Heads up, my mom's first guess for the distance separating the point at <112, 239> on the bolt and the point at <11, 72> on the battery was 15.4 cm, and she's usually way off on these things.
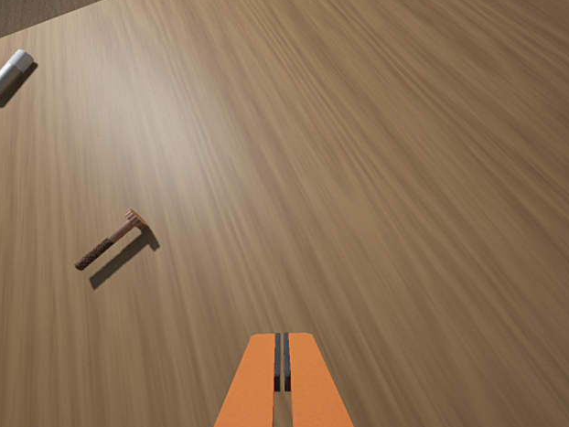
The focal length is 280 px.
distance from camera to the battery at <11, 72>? approximately 22 cm
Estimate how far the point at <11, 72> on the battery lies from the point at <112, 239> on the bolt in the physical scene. approximately 19.1 cm
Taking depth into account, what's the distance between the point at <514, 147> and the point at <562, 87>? approximately 5.1 cm
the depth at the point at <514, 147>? approximately 14 cm
